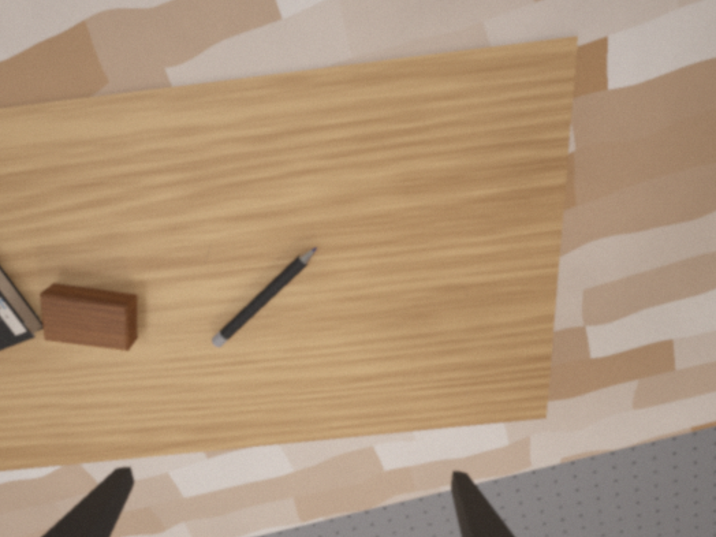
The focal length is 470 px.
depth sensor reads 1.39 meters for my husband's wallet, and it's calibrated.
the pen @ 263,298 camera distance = 0.31 meters
